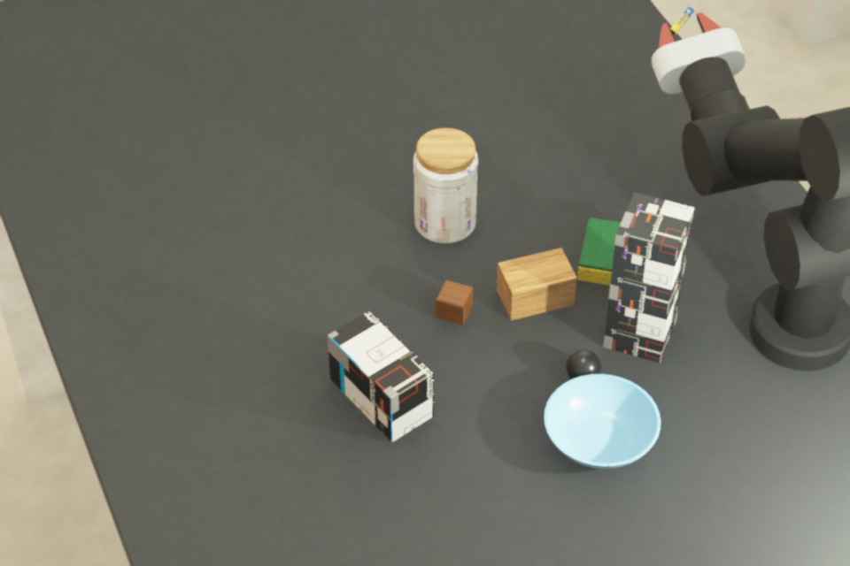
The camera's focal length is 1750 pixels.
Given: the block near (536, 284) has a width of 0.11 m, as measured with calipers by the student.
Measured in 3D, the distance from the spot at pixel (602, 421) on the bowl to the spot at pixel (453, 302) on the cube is 0.27 m.
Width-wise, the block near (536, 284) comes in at 0.11 m.
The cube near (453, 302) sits 2.4 m from the camera.
